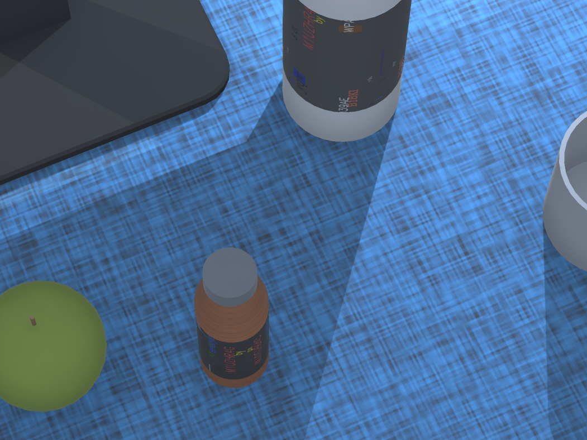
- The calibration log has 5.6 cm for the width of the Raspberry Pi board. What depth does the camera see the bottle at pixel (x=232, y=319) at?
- 103.9 cm.
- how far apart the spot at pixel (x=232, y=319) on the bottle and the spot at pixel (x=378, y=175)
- 19.3 cm.
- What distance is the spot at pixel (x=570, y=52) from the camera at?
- 122.8 cm.
